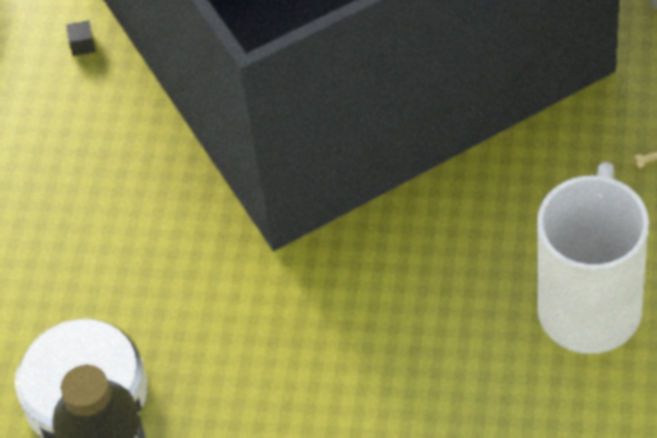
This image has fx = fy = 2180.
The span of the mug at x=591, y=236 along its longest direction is 13 cm.
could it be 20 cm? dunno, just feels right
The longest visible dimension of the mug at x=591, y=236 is 13 cm.
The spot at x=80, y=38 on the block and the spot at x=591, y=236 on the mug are 43 cm apart.
